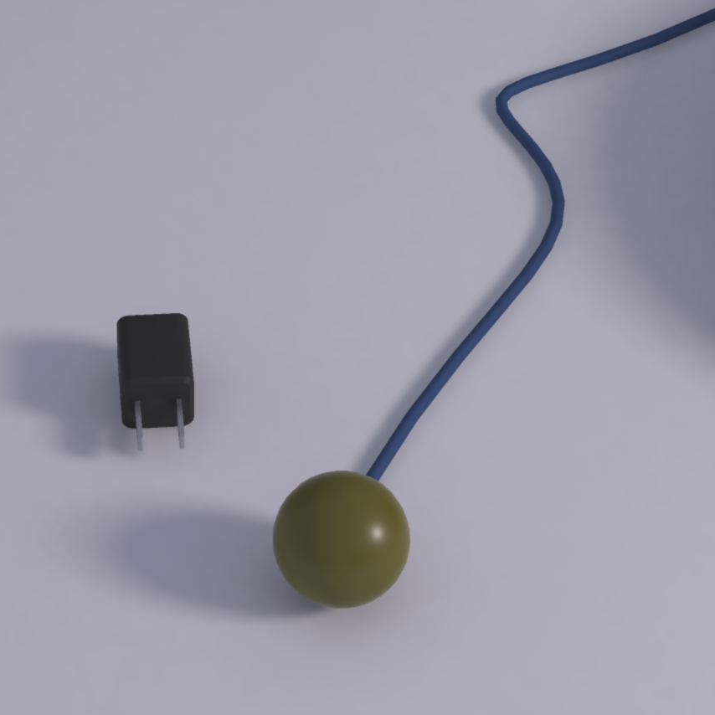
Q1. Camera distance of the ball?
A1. It's roughly 29.3 inches from the lens.

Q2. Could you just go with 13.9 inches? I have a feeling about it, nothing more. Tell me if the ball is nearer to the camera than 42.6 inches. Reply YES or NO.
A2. YES.

